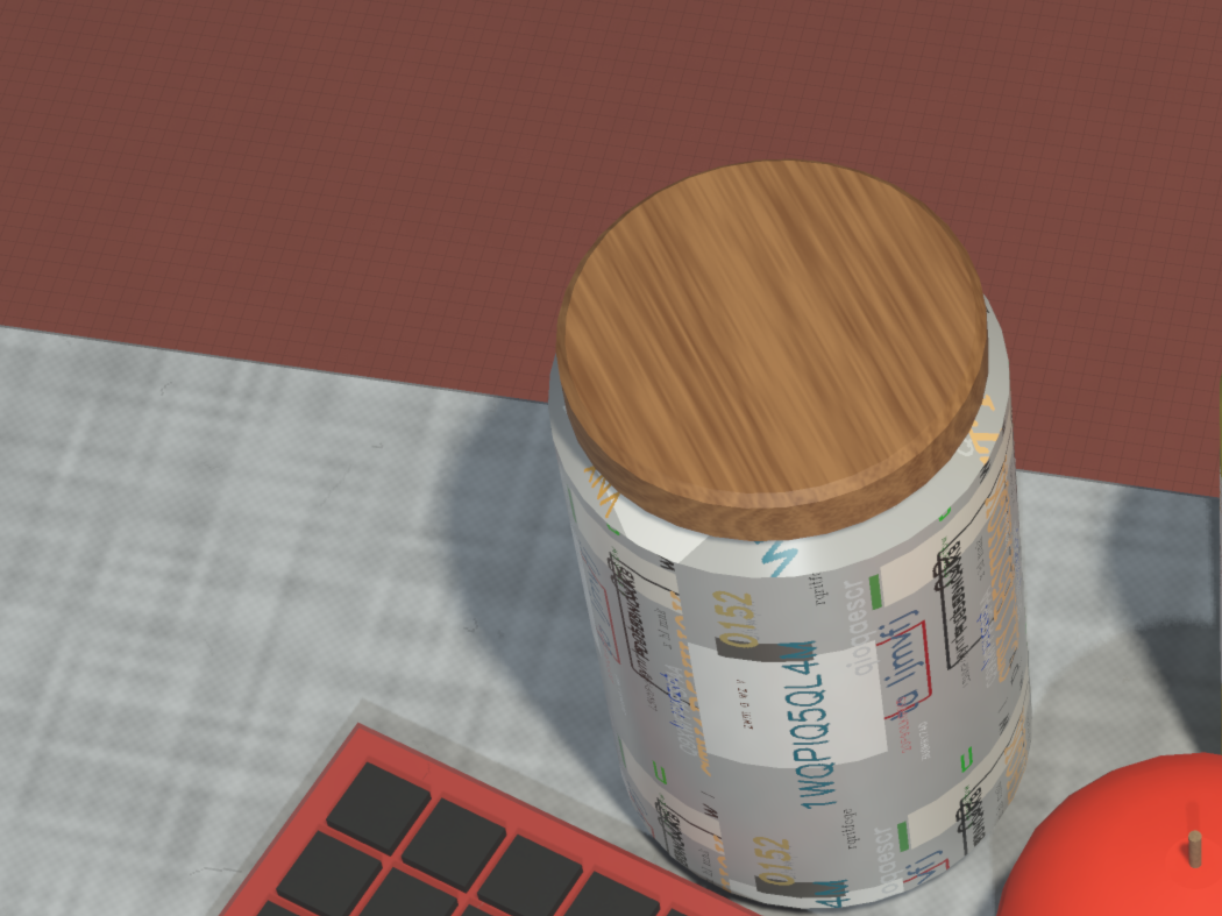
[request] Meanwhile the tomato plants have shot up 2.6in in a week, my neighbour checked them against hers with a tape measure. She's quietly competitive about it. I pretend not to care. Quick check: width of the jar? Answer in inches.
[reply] 3.4
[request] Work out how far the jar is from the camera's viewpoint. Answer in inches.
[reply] 35.2
